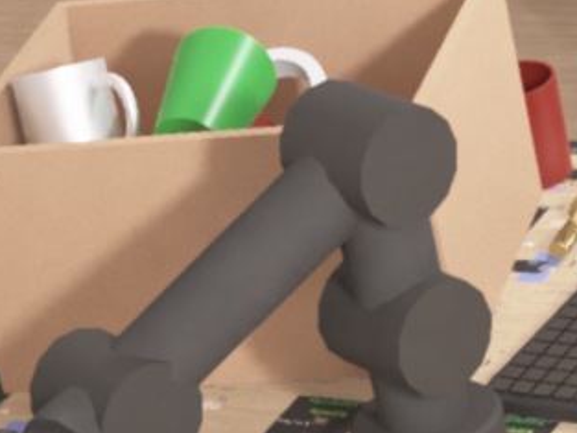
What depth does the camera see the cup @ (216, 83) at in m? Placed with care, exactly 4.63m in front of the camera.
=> 4.63m.
